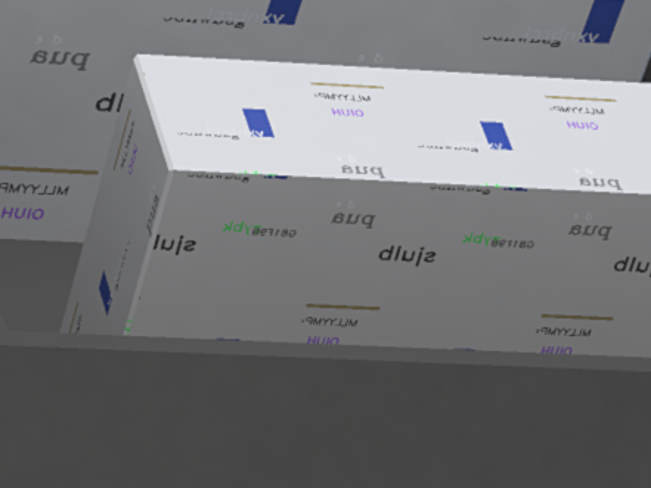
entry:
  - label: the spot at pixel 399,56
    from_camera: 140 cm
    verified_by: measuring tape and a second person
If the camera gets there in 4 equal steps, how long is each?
35 cm.

